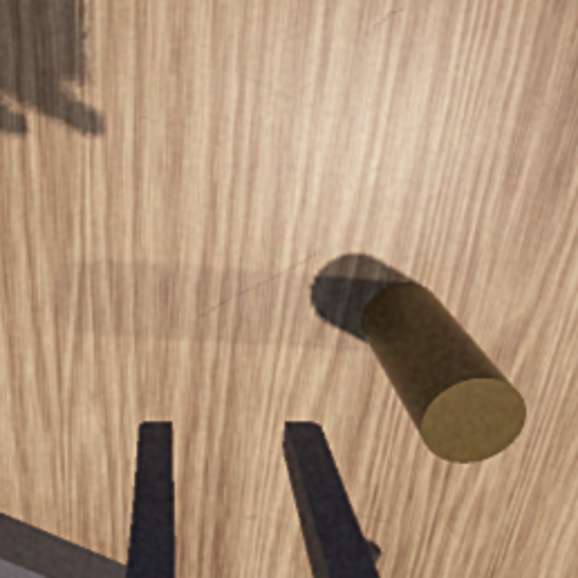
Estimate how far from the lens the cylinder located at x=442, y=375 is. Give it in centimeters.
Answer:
The cylinder located at x=442, y=375 sits about 18.1 cm away.
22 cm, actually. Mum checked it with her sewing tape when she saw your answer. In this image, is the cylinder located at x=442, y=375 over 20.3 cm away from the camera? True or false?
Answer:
true
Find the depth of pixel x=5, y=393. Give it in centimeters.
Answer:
26.5 cm from the camera.
